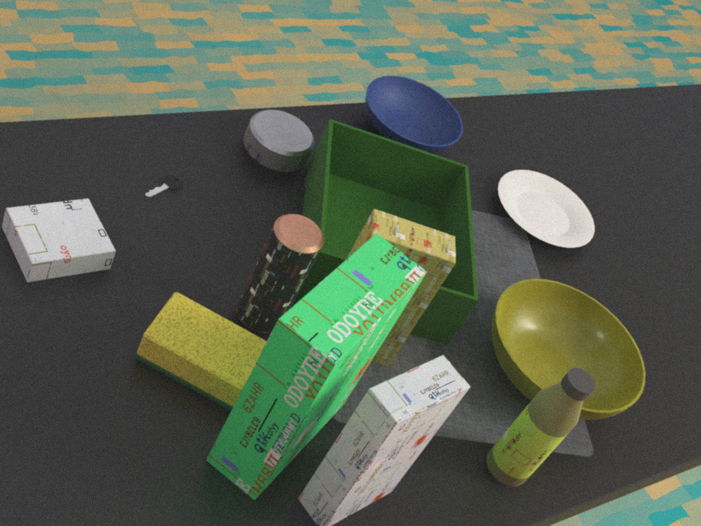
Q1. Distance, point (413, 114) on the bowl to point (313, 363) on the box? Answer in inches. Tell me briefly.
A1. Close to 28.5 inches.

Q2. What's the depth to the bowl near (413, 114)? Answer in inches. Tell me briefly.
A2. Maybe 59 inches.

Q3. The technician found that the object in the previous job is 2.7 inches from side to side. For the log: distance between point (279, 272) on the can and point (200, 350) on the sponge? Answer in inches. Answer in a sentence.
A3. They're about 4.3 inches apart.

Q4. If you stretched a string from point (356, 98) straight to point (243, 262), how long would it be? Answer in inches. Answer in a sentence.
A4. It's about 72.3 inches.

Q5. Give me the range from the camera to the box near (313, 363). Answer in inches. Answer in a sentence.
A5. It's 33.4 inches away.

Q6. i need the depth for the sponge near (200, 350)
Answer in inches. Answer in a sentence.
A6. It's roughly 40.2 inches from the lens.

